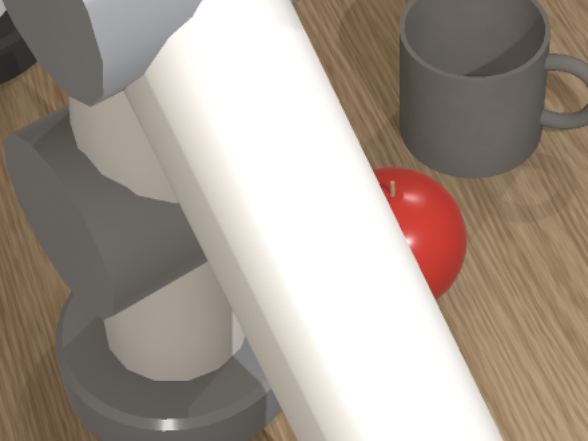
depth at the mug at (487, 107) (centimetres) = 97
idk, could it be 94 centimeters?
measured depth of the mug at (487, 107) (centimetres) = 97
